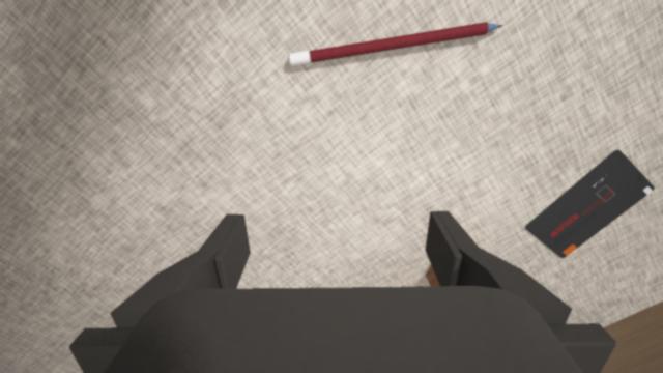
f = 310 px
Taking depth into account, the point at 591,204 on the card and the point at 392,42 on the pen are 207 mm apart.
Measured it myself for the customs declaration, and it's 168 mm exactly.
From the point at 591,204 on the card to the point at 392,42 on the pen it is 168 mm.
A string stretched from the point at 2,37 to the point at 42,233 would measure 120 mm.
